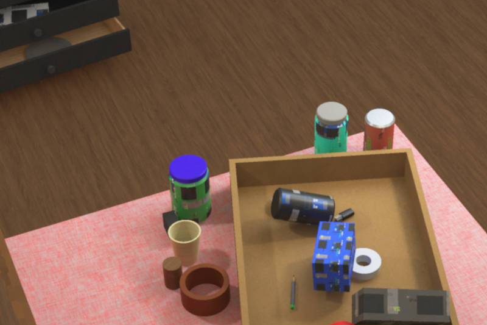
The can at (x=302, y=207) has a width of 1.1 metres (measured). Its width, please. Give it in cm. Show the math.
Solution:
1.1 metres can't be right, so I'll go by the picture.
Distance ≈ 226.6 cm
Endpoints: (300, 223), (305, 192)
Size in the image = √((305 - 300)² + (223 - 192)²) = 31 px
Focal length ≈ 1090 px
Physical size = distance · size in the image / focal length = 226.6 · 31 / 1090 = 6.4 cm
